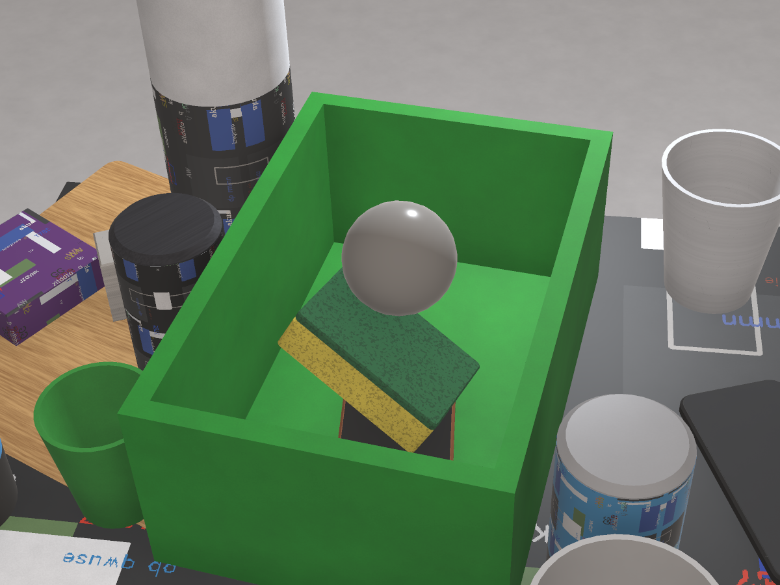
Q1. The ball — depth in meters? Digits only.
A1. 0.697

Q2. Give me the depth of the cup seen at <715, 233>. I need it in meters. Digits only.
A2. 0.785

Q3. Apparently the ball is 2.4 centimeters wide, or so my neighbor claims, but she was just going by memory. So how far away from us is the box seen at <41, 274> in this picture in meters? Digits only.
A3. 0.848

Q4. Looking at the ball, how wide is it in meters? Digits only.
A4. 0.065

